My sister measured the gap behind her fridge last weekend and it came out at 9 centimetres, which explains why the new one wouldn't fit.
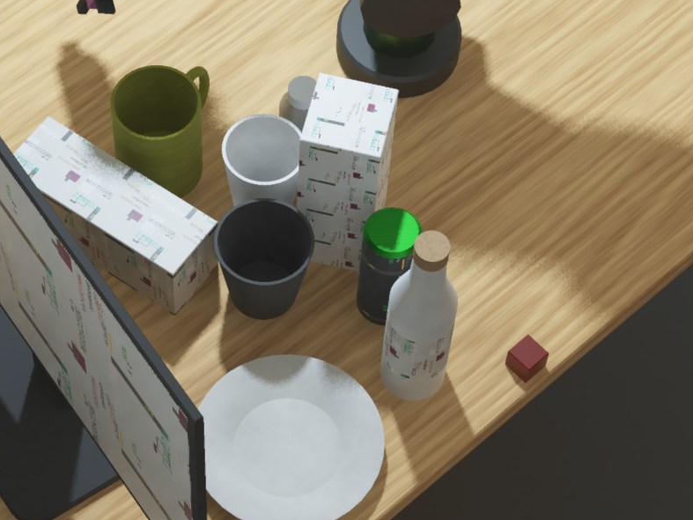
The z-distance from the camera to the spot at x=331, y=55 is 212 centimetres.
